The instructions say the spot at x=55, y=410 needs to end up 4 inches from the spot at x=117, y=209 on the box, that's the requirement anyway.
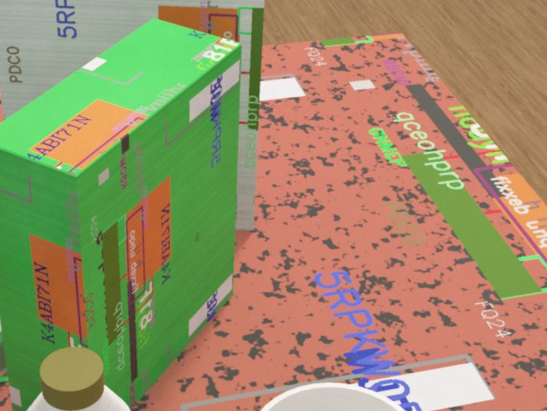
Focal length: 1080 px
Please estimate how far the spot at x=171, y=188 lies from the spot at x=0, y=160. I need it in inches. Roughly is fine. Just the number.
4

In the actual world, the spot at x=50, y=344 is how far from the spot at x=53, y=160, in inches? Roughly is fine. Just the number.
5

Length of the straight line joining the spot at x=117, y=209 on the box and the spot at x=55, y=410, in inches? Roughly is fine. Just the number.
5

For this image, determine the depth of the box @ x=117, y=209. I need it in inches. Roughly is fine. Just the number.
23

